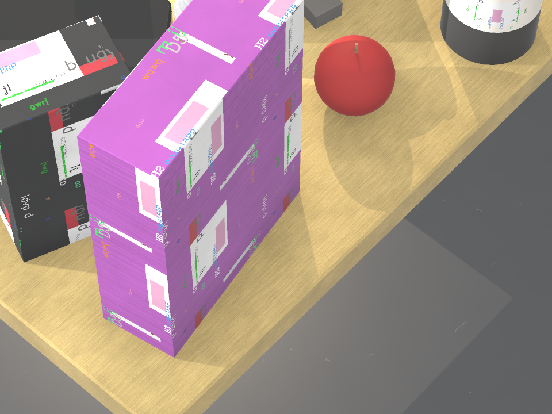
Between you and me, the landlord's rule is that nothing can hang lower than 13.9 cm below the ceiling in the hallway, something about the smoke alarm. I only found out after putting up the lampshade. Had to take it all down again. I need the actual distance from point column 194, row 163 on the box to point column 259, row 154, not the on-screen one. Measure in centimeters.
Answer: 11 cm
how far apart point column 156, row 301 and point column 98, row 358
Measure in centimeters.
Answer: approx 8.1 cm
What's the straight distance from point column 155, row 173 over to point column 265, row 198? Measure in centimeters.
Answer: I get 20.8 cm.
